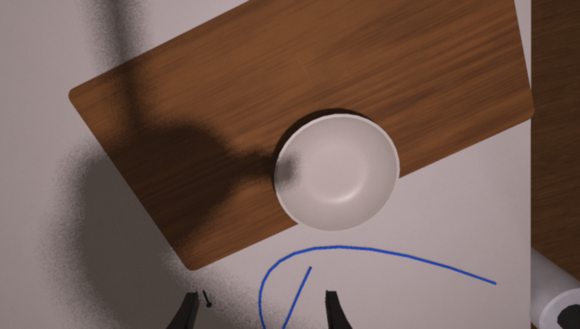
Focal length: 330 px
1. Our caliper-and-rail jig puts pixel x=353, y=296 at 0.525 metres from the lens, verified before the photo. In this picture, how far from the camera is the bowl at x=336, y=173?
0.448 metres.
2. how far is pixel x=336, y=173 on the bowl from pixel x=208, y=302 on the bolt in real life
0.273 metres.
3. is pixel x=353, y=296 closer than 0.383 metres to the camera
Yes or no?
No.
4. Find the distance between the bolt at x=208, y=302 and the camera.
0.497 metres.
